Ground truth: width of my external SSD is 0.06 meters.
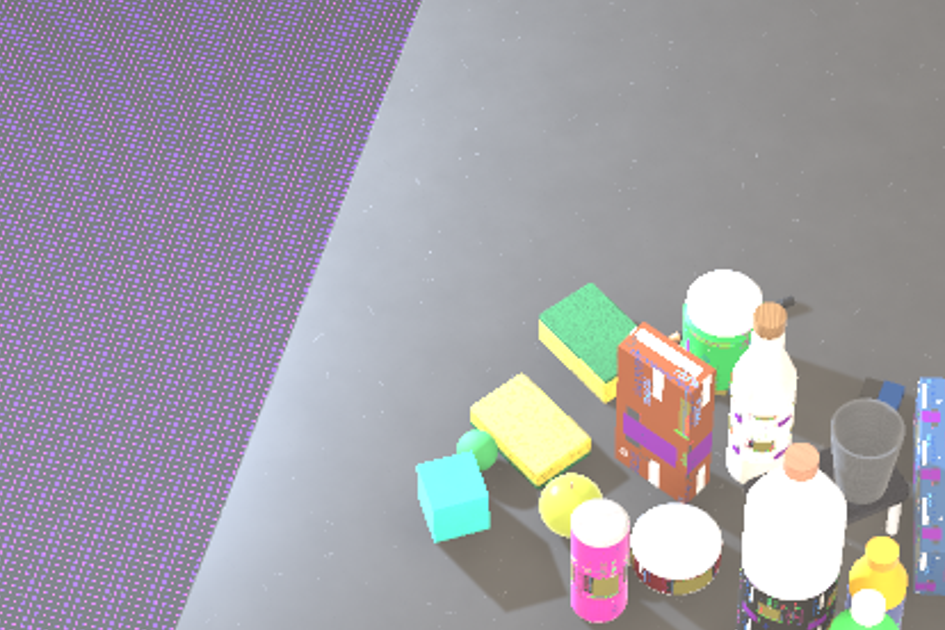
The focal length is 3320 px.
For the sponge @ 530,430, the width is 0.07 meters.
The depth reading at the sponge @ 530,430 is 3.18 meters.
